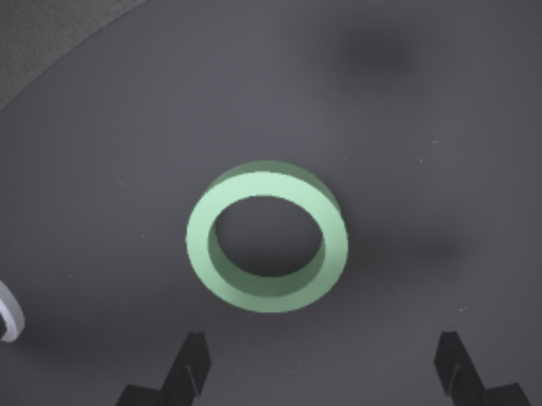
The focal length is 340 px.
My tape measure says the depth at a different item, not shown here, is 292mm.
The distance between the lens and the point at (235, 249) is 244mm.
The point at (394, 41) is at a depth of 180mm.
